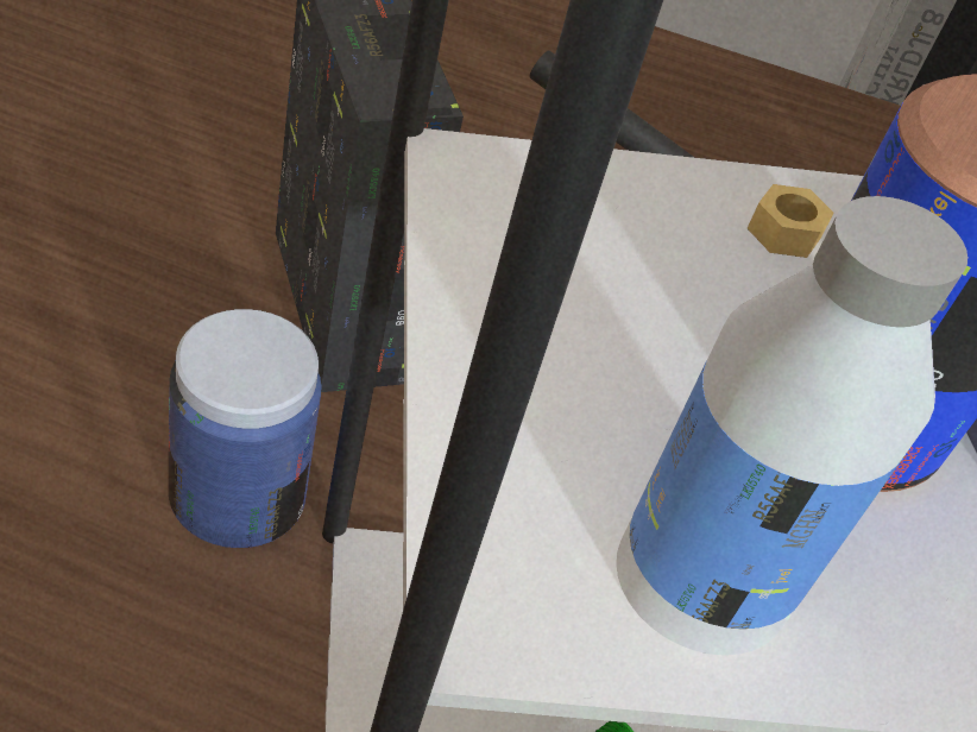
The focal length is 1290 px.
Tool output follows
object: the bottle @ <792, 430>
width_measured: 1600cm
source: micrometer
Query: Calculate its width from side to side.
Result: About 5.3cm, going by the photo. Is 1600cm a typo?
